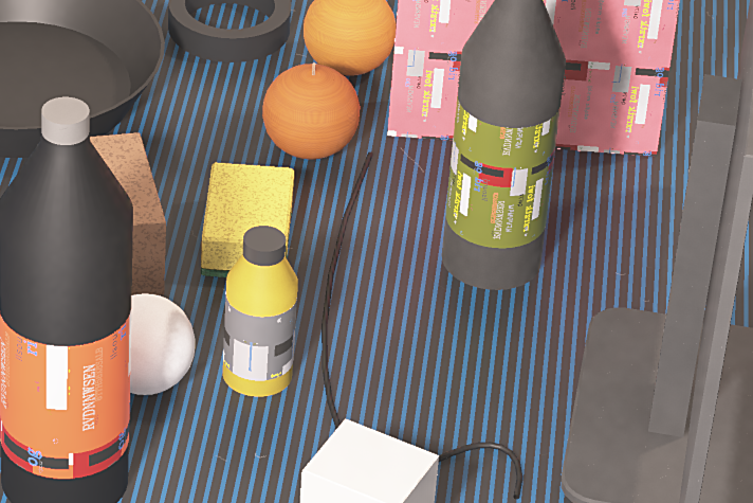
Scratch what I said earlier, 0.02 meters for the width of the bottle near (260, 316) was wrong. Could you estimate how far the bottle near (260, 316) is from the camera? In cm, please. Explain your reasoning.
Real size ≈ 4.9 cm
Endpoints: (226, 308), (295, 312)
Size in the image = √((295 − 226)² + (312 − 308)²) = 69 px
Focal length ≈ 2960 px
Distance from the camera = focal length × real size / size in the image = 2960 × 4.9 / 69 = 210.2 cm
